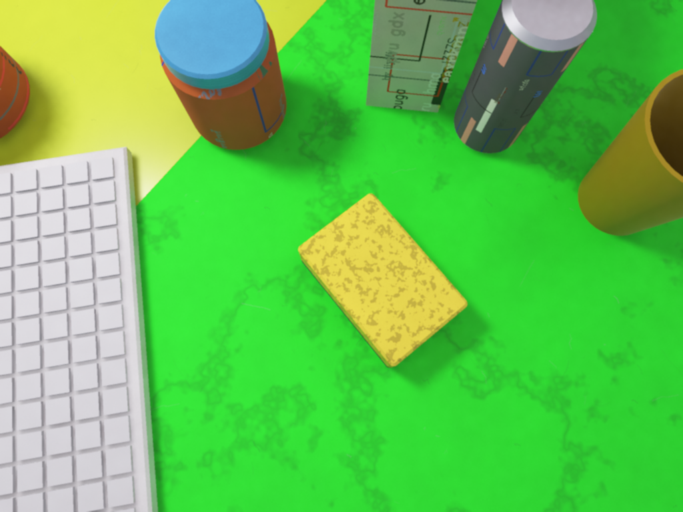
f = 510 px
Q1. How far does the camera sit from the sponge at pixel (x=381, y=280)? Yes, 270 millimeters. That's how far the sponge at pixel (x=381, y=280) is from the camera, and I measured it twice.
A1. 270 millimeters

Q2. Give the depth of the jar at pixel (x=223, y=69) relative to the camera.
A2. Approximately 244 millimeters

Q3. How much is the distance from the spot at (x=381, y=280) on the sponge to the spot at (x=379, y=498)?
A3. Approximately 114 millimeters

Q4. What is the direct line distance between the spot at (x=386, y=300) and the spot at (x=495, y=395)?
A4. Approximately 82 millimeters

